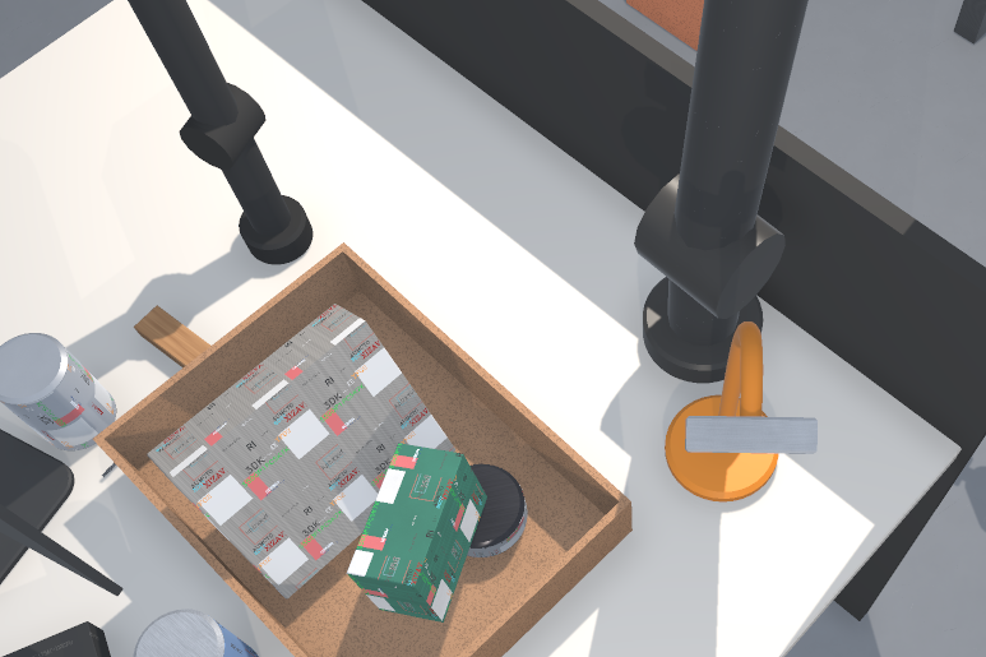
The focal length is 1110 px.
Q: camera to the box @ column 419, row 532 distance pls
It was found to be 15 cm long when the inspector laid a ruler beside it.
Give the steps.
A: Actual span = 15.0 cm, as given
Edges: (390, 611), (446, 451)
Span in the image = sqrt((446 - 390)**2 + (611 - 451)**2) = 170 px
Depth = focal length * actual span / span in the image = 1110 * 15.0 / 170 = 97.9 cm
